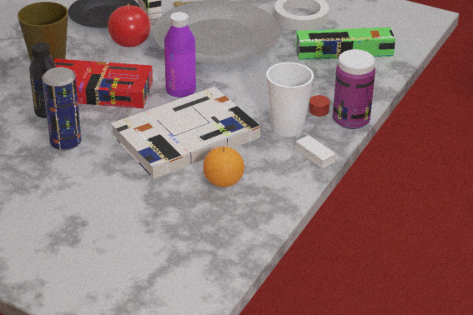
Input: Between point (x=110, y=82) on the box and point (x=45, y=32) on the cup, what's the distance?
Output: A string stretched from point (x=110, y=82) on the box to point (x=45, y=32) on the cup would measure 0.5 feet.
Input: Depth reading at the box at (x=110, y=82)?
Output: The distance from the camera to the box at (x=110, y=82) is 5.7 feet.
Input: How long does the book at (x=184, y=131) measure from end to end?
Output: The longest visible dimension of the book at (x=184, y=131) is 0.7 feet.
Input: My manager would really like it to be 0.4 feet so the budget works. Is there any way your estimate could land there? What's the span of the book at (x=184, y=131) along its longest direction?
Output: The longest visible dimension of the book at (x=184, y=131) is 0.7 feet.
